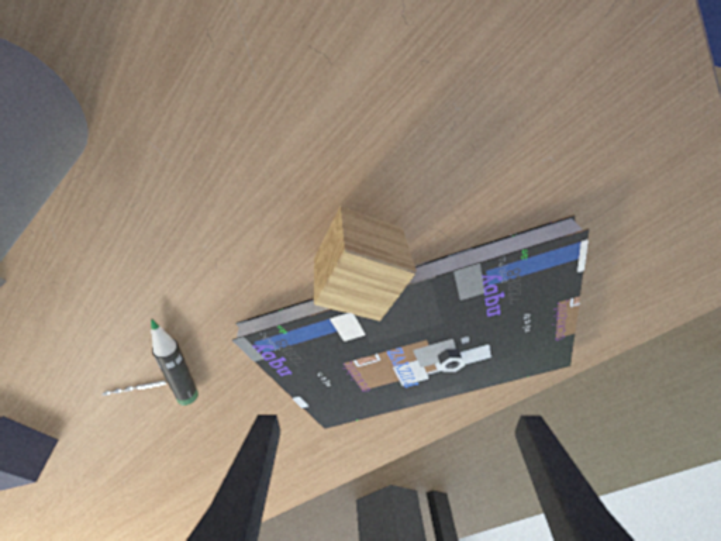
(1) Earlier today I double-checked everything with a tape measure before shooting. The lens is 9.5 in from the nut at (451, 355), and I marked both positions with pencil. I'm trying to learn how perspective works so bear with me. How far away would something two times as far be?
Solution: Going by the figure you gave, it's 19 in.
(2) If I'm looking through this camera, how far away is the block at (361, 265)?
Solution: 6.1 in.
